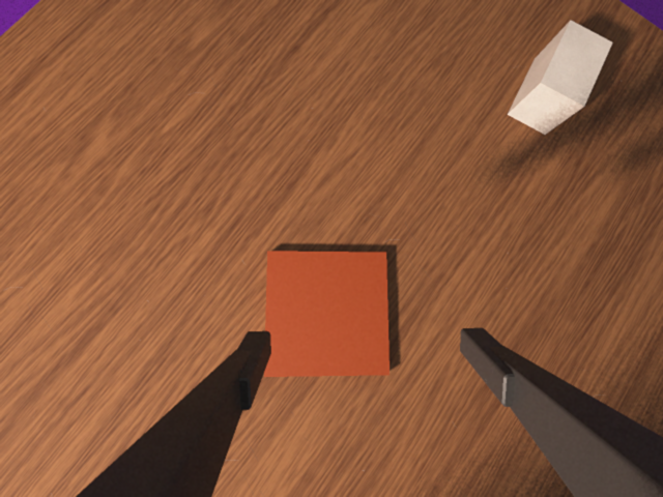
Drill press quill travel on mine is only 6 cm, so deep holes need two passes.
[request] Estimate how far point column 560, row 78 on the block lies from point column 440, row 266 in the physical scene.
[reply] 14 cm.
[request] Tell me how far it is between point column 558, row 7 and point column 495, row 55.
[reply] 7 cm.
